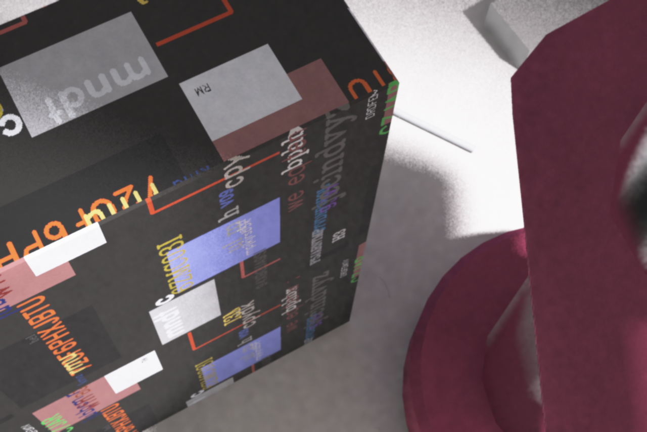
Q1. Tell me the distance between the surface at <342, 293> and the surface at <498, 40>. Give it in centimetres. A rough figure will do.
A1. ~18 cm

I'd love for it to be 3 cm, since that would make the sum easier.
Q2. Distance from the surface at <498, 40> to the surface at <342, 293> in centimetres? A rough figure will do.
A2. ~18 cm

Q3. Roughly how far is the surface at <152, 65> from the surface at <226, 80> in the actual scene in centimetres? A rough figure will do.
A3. ~2 cm

